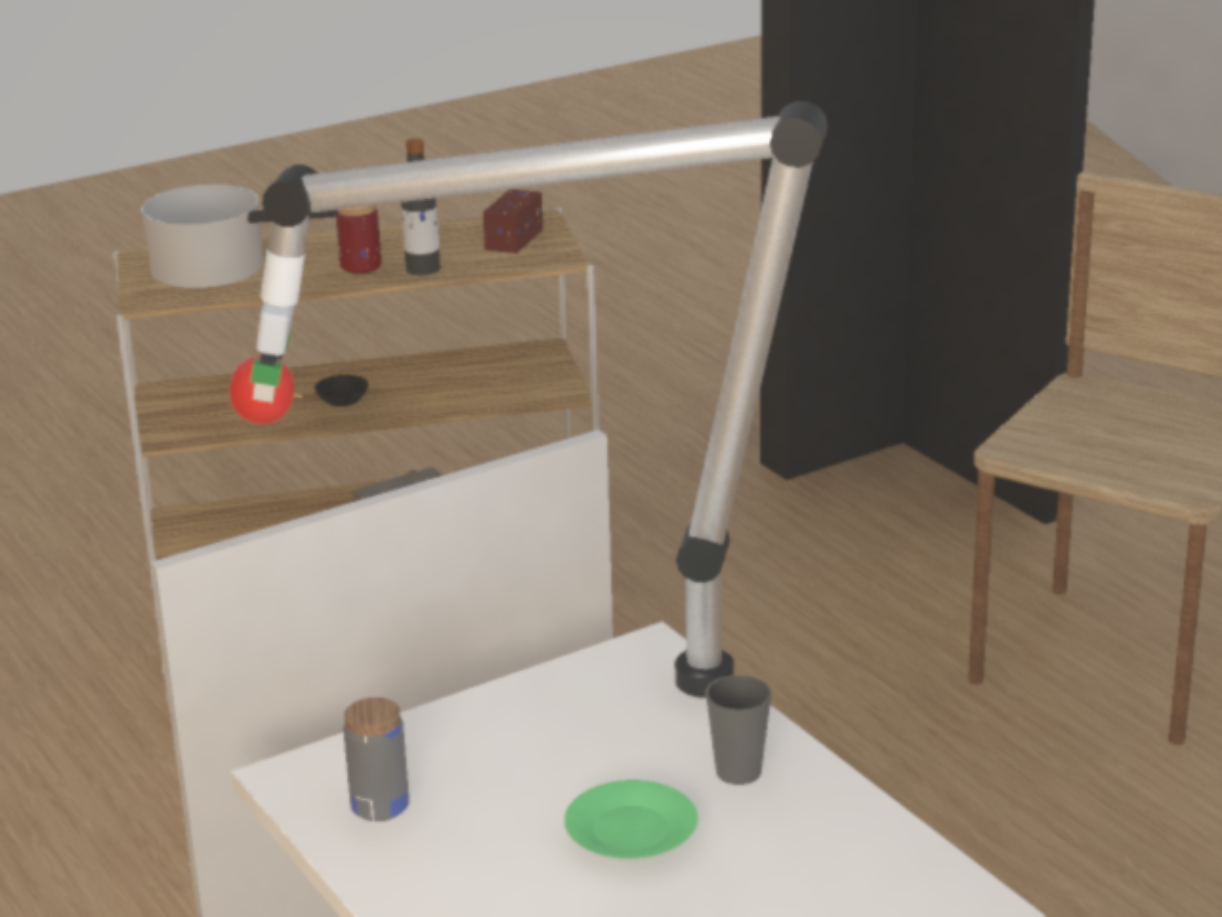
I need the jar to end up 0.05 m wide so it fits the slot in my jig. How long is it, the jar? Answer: Around 0.14 m, longest side.
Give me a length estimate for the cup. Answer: Around 0.13 m long.
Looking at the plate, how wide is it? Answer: 0.15 m wide.
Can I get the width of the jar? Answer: I'd put it at 0.07 m.
